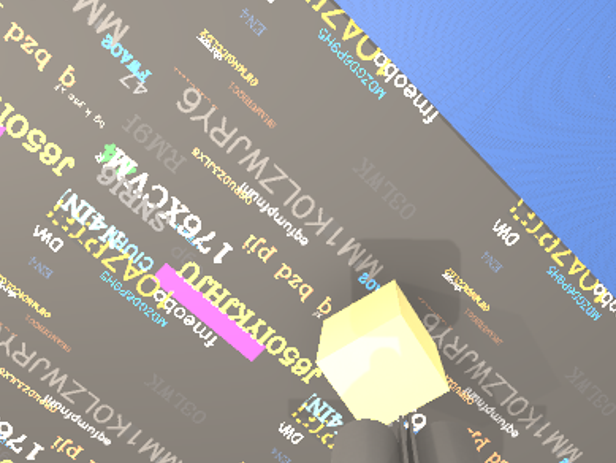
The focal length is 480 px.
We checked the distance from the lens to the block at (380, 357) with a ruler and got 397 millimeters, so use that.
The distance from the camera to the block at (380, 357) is 397 millimeters.
